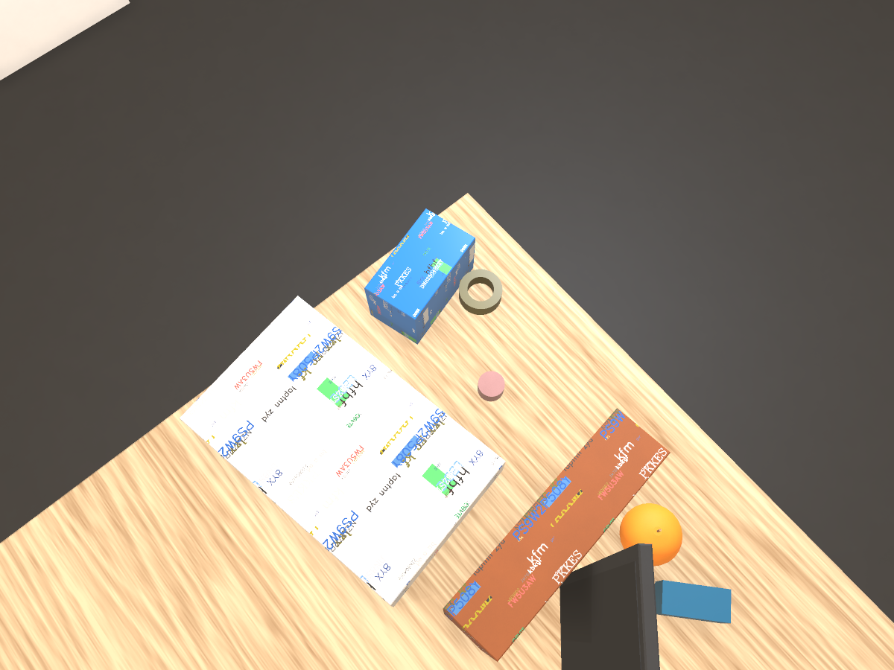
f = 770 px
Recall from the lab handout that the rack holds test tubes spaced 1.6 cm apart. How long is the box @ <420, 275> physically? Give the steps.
Depth ≈ 89.9 cm
Edges: (385, 323), (456, 226)
Size in pixels = √((456 - 385)² + (323 - 226)²) = 120 px
Actual size = depth × size in pixels / focal length = 89.9 × 120 / 770 = 14.0 cm
